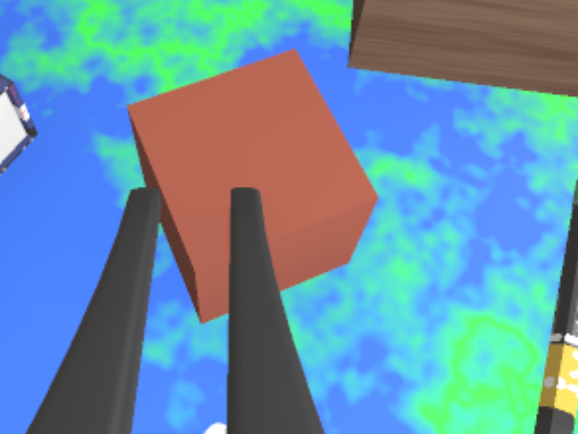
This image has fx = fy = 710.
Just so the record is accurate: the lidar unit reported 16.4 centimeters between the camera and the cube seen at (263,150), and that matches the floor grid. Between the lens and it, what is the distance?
It's 16.4 centimeters, as stated.

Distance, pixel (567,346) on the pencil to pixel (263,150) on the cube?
9.4 centimeters

